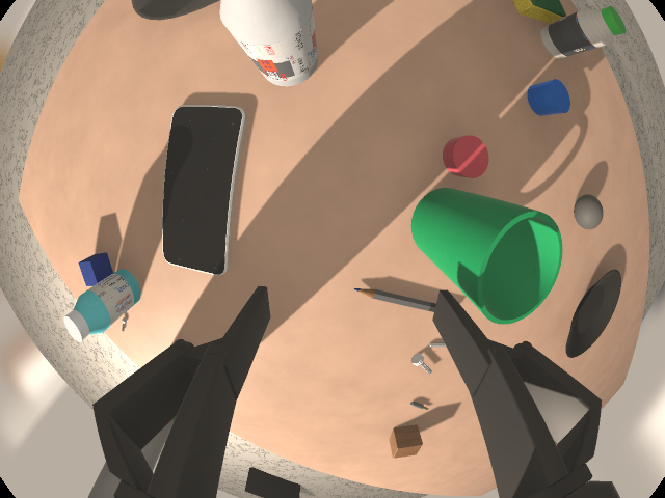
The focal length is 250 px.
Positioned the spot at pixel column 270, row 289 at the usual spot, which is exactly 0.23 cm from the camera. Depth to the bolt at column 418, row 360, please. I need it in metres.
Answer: 0.252 m
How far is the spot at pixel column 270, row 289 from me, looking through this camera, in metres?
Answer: That 0.23 cm doesn't fit this picture. I'd estimate 0.234 m.
